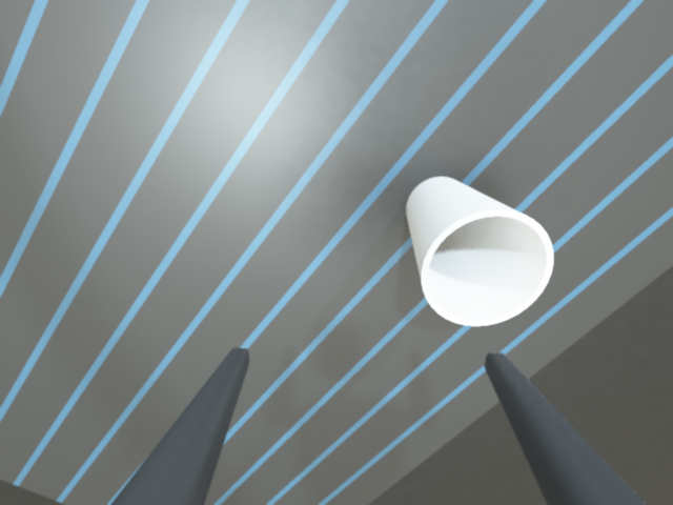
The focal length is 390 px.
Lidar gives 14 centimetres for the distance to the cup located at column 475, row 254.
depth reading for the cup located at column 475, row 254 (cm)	14
